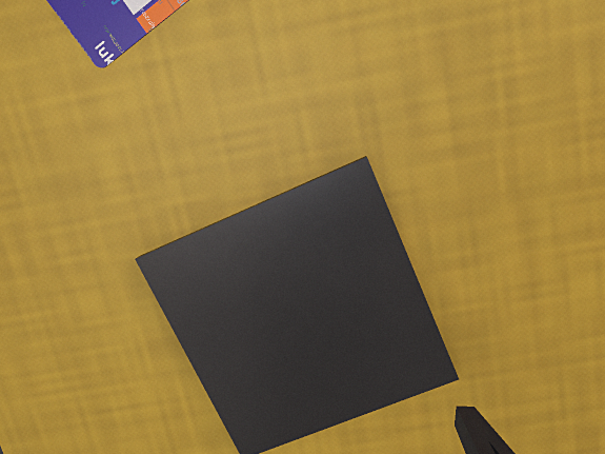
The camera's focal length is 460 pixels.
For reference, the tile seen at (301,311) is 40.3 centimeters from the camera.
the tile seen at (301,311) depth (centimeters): 40.3
